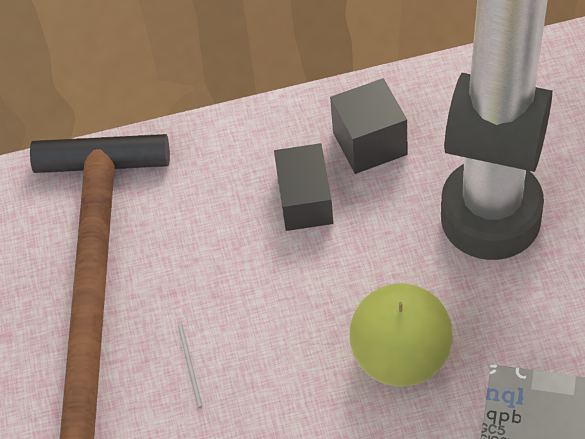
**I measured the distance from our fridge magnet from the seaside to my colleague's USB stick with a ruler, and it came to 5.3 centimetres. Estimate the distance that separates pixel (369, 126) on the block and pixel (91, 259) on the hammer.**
24 centimetres

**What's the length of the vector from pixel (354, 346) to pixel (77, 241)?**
24.5 centimetres

